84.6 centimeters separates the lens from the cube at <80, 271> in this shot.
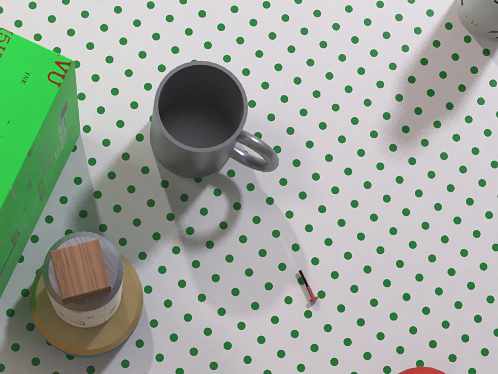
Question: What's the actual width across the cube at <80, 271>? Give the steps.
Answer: Depth = 84.6 cm (as stated)
Edge pixels: (56, 278), (105, 265)
Size in the image = sqrt((105 - 56)^2 + (278 - 265)^2) = 51 px
Focal length ≈ 1340 px
True size = depth * size in the image / focal length = 84.6 * 51 / 1340 = 3.2 cm
